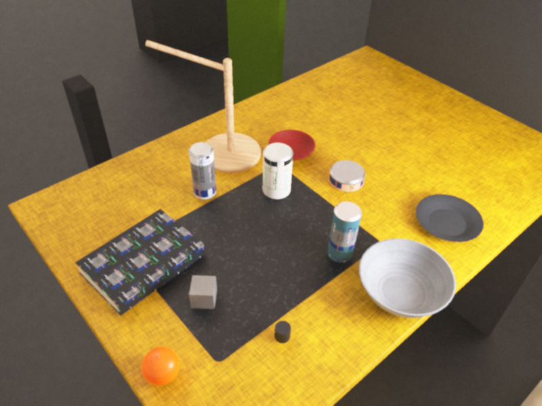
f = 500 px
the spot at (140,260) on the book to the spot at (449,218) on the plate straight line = 68.7 cm.
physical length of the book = 21.2 cm.
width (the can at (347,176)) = 8.3 cm.
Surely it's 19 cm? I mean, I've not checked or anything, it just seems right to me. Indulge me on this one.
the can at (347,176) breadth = 8.3 cm.
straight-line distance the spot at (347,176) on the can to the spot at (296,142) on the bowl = 20.2 cm.
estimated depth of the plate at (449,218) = 113.7 cm.
